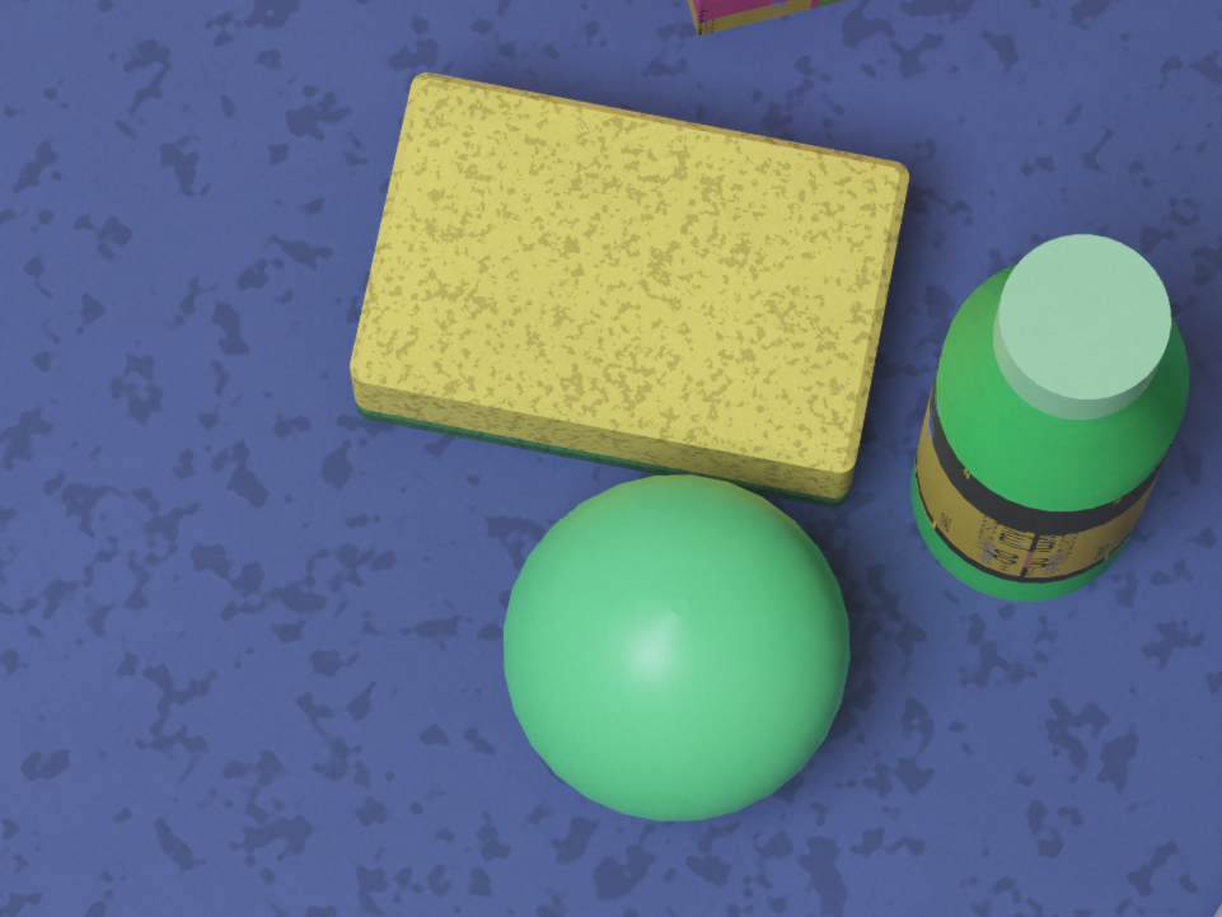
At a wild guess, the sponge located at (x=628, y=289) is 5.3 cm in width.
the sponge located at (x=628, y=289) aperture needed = 6.8 cm.
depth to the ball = 86.3 cm.
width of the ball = 6.4 cm.
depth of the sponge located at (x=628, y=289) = 91.7 cm.
